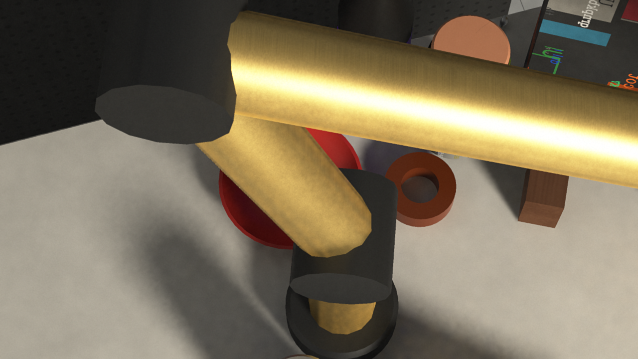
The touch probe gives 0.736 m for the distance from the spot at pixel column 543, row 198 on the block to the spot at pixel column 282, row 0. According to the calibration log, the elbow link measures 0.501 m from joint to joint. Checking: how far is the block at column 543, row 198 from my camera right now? The camera is 1.221 m from the block at column 543, row 198.
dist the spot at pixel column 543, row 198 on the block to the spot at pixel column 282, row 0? It comes to 0.736 m.
